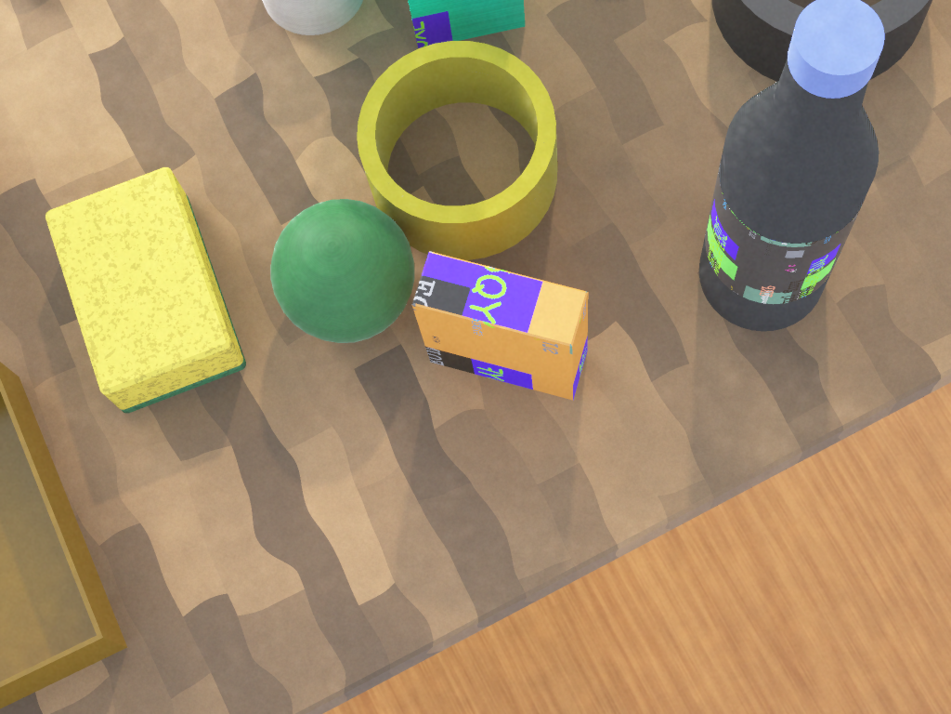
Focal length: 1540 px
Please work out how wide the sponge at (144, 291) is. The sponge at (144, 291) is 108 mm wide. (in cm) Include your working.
Real size ≈ 10.8 cm, as given
No estimate is needed, so the answer is 10.8 cm.
